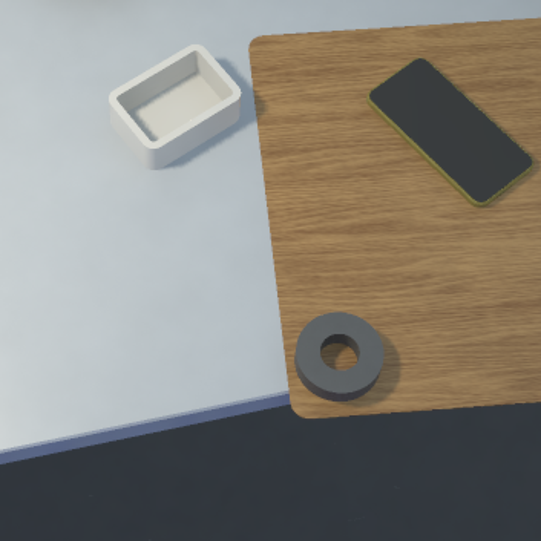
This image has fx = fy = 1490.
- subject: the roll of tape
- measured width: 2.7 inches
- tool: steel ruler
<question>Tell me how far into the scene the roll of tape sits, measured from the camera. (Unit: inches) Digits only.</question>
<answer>45</answer>
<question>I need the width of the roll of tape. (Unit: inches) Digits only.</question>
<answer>2.7</answer>
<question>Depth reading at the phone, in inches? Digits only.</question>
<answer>49.6</answer>
